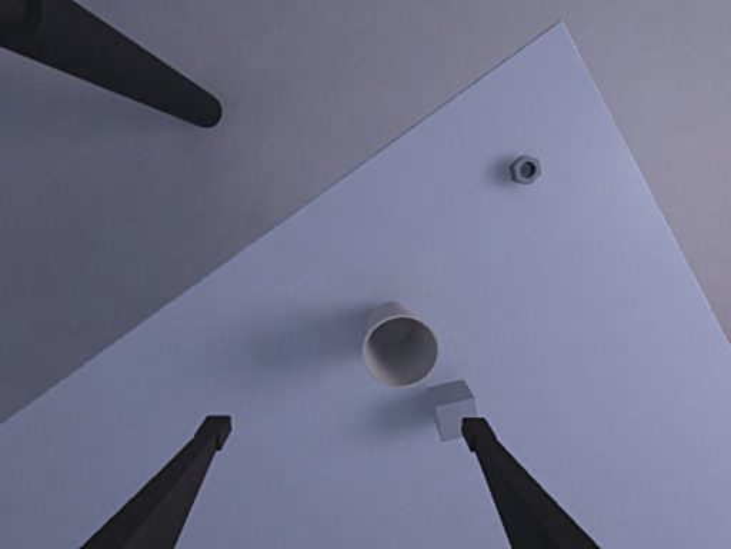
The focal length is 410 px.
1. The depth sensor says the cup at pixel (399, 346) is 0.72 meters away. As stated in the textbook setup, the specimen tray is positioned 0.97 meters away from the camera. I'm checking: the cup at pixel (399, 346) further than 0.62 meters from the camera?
yes
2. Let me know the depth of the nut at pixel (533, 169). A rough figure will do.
approx. 0.67 meters
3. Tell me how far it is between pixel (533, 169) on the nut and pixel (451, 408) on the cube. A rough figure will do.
approx. 0.42 meters
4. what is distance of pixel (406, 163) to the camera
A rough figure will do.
approx. 0.67 meters
